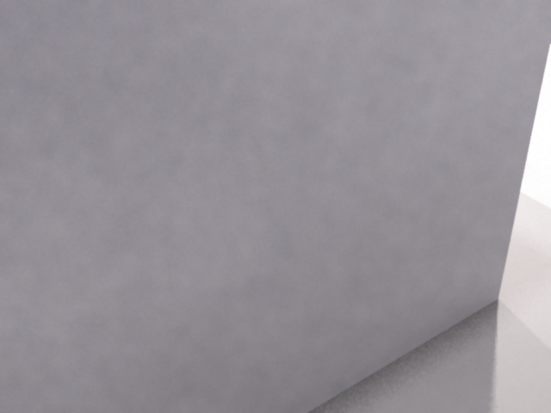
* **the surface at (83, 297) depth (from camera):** 218 mm
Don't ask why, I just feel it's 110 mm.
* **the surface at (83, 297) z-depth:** 218 mm
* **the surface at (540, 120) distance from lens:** 2328 mm
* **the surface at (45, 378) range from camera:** 224 mm
